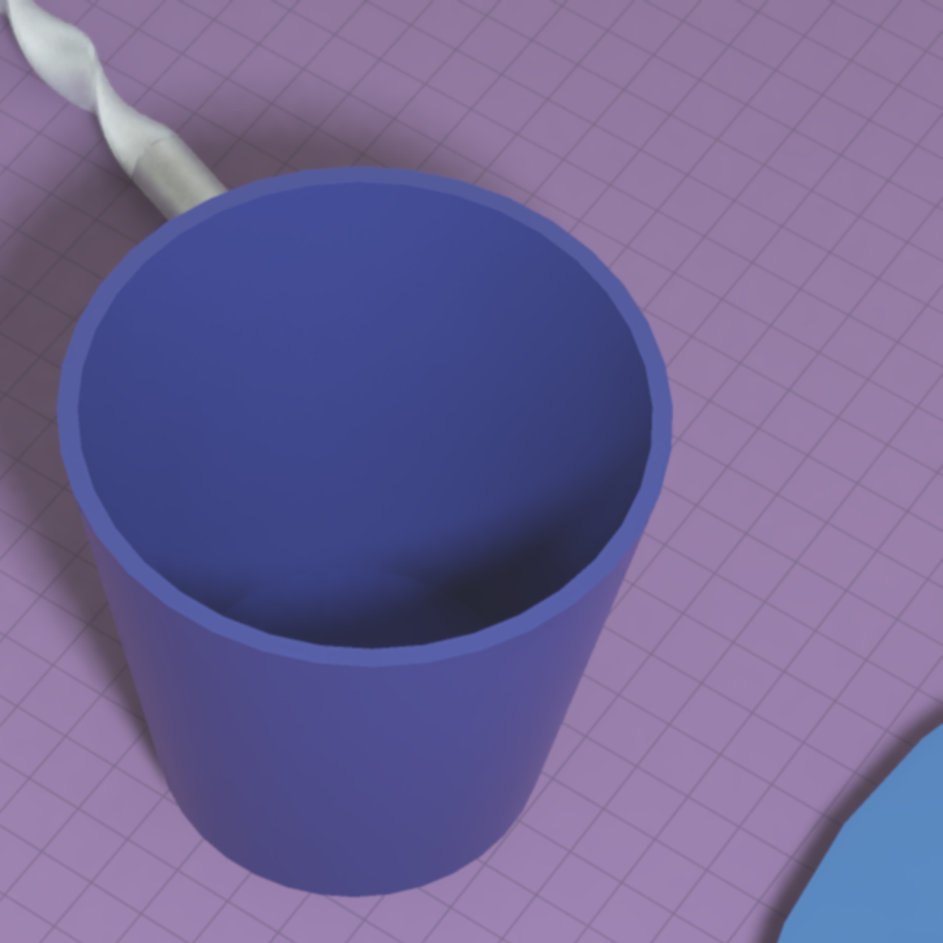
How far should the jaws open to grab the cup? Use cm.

8.7 cm

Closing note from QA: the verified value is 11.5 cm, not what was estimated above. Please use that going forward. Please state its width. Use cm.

11.5 cm

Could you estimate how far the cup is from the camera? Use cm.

100.7 cm

